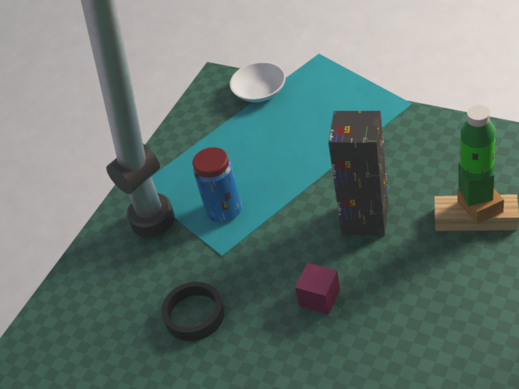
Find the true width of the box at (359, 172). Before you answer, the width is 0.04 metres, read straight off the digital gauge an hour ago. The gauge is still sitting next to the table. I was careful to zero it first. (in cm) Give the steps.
True size = 4.0 cm (your figure)
There's nothing to calculate: the width is 4.0 cm.
